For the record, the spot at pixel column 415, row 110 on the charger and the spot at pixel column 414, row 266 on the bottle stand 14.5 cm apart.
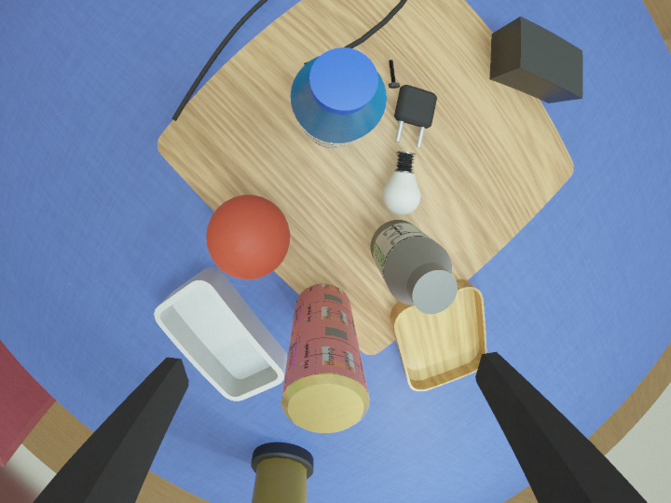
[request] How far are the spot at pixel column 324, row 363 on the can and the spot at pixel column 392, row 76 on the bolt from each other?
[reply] 24.8 cm
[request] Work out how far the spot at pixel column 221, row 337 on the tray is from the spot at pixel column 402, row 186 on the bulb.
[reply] 25.4 cm
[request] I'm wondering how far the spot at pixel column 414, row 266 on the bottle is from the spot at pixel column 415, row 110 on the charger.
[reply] 14.5 cm
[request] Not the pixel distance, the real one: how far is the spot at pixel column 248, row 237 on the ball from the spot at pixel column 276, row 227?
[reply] 2.4 cm
